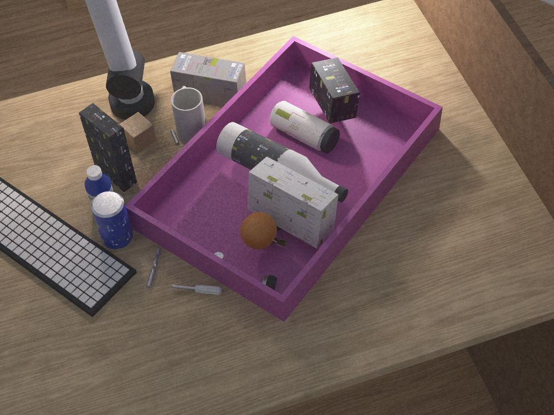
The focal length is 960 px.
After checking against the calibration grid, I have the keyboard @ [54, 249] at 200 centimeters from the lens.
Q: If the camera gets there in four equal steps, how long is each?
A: 50 centimeters.
